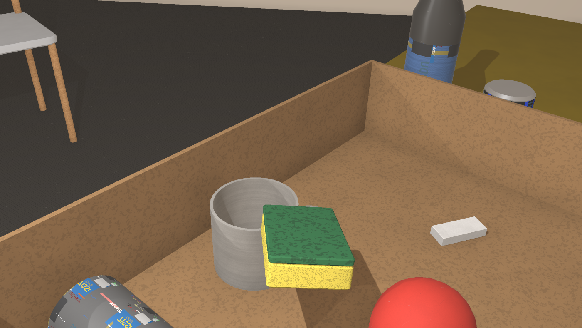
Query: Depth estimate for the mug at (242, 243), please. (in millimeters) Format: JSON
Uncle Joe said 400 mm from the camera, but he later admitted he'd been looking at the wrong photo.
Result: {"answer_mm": 487}
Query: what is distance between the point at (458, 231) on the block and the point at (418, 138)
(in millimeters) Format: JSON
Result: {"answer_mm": 202}
